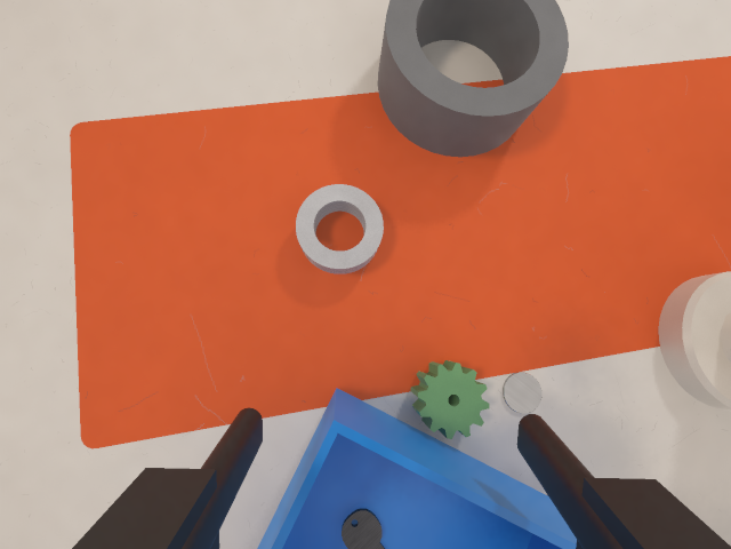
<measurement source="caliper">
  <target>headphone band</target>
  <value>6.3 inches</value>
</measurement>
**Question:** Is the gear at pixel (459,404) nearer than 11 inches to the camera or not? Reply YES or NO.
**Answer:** YES

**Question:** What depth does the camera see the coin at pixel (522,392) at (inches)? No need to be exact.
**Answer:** 9 inches

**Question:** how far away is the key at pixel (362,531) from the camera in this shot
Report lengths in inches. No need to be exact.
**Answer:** 8 inches

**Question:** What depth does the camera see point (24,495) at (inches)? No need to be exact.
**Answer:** 8 inches

